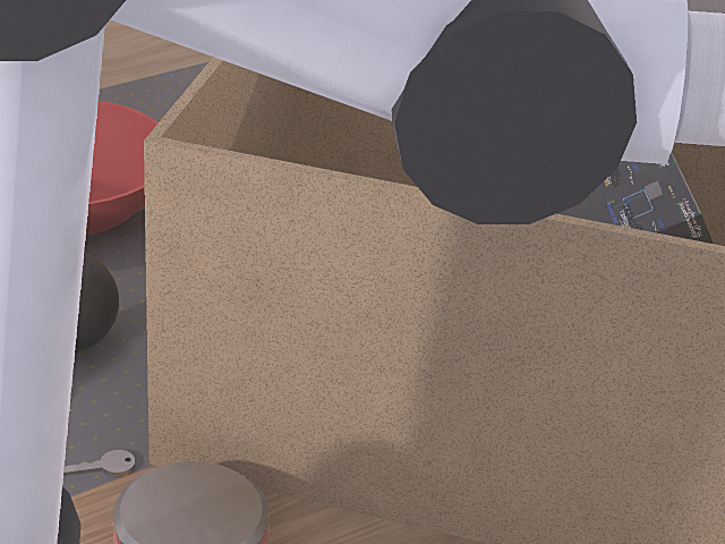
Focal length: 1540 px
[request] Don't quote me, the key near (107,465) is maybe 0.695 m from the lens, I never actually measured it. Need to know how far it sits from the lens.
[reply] 0.912 m
